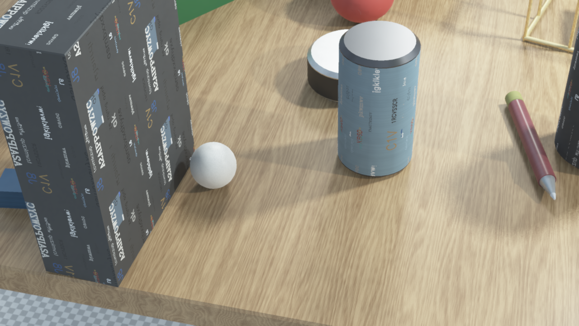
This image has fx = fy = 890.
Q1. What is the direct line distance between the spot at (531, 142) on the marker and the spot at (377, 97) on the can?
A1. Roughly 161 mm

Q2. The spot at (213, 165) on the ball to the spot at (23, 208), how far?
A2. Roughly 167 mm

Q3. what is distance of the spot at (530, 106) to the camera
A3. Roughly 847 mm

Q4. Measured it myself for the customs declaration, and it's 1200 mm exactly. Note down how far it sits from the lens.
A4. 1200 mm

